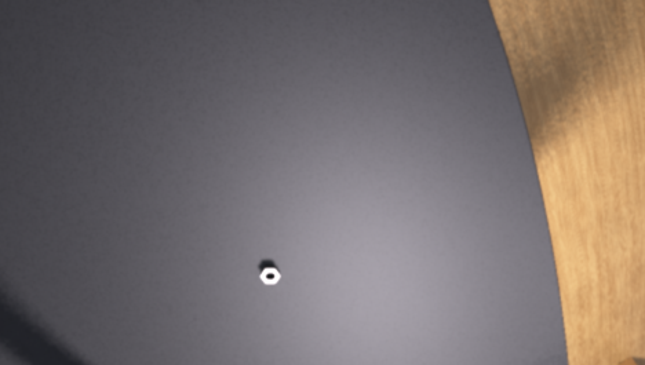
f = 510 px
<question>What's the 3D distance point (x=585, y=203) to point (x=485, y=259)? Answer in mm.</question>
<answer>904mm</answer>
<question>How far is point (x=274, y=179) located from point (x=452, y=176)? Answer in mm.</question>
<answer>130mm</answer>
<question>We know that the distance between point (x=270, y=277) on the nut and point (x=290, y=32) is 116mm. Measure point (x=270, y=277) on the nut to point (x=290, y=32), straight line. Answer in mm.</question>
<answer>116mm</answer>
